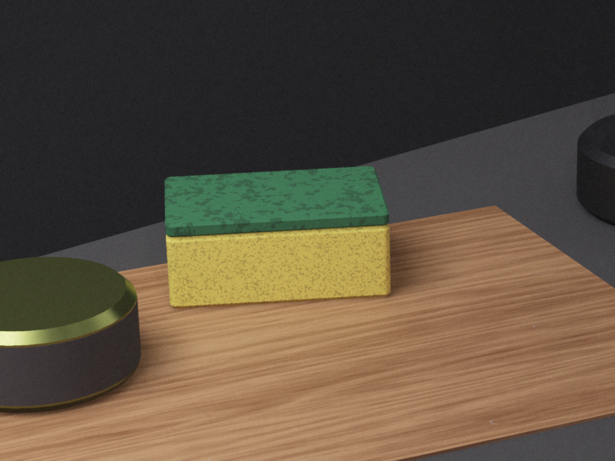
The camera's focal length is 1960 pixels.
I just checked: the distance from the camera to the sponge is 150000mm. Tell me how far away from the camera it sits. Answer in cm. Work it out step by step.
150000mm can't be right, so I'll go by the picture.
Real span ≈ 9.7 cm
Edges: (166, 243), (389, 230)
Apparent span = √((389 - 166)² + (243 - 230)²) = 223 px
Depth = focal length · real span / apparent span = 1960 · 9.7 / 223 = 85.3 cm
